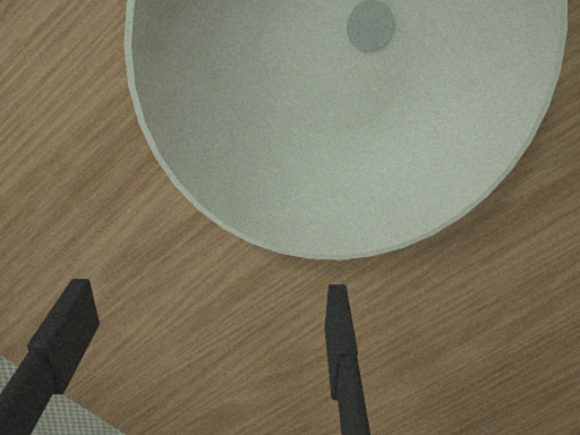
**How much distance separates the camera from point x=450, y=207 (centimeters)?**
23.6

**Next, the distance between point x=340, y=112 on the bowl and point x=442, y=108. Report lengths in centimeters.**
5.4

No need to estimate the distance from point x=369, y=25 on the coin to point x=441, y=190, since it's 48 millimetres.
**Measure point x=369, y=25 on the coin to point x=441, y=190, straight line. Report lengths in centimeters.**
4.8

